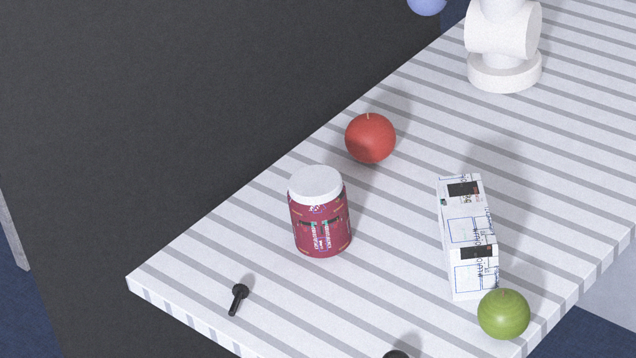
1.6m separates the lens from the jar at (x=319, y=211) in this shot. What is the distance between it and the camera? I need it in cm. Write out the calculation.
Distance from the camera = 160.0 cm (your figure)
No estimate is needed, so the answer is 160.0 cm.
